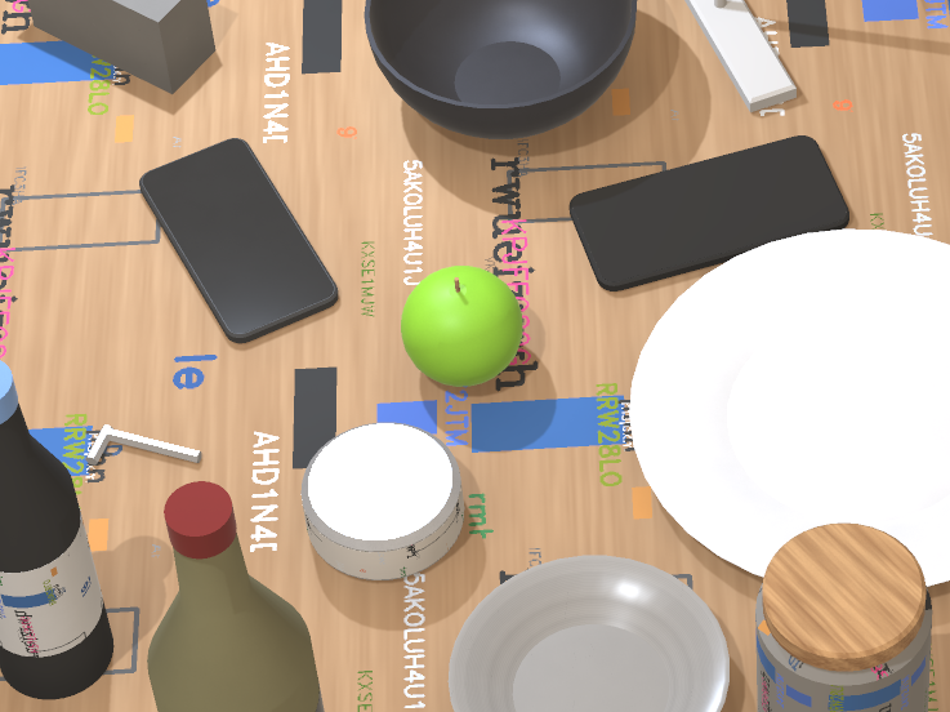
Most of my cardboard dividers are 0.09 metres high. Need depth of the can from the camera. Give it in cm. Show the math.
Physical size: about 8.3 cm
Edge pixels: (305, 512), (461, 490)
Size in pixels = sqrt((461 - 305)^2 + (512 - 490)^2) = 158 px
Focal length: about 3680 px
Depth = focal length * physical size / size in pixels = 3680 * 8.3 / 158 = 193.3 cm
